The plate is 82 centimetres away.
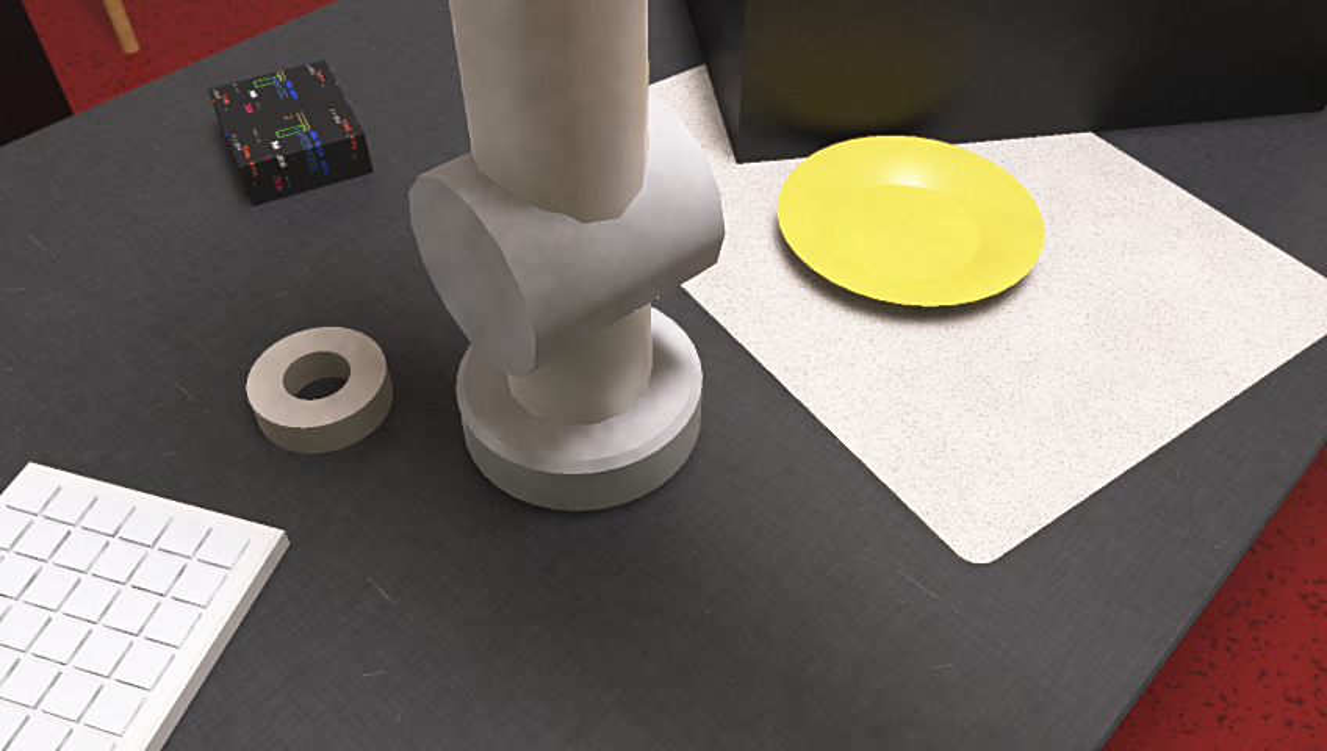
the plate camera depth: 82 centimetres
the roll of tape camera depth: 71 centimetres
